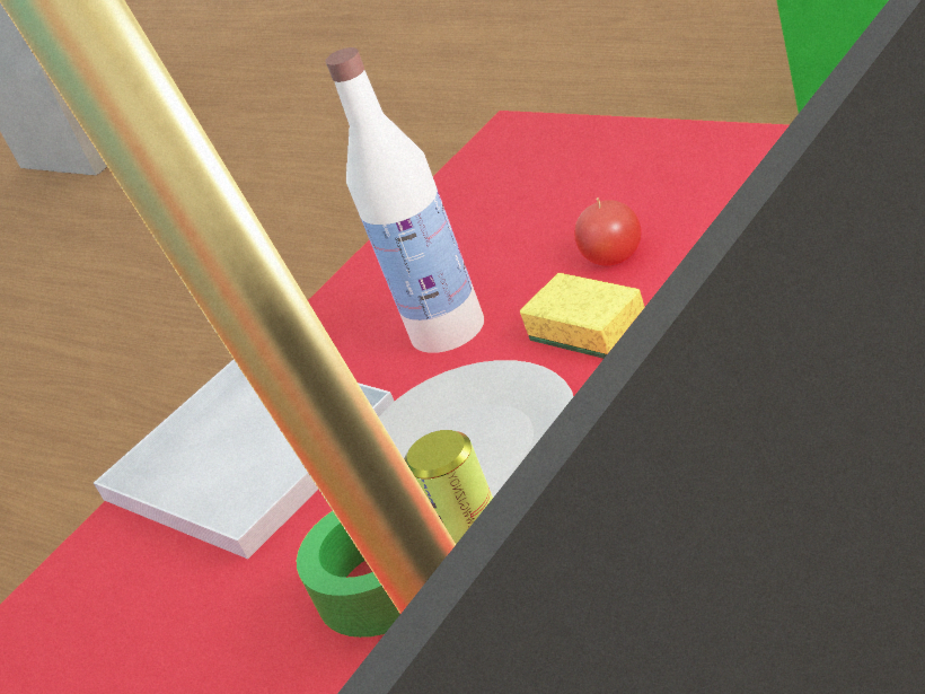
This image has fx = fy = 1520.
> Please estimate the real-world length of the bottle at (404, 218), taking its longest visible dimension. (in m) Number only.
0.31
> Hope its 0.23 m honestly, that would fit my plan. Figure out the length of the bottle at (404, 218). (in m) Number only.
0.31
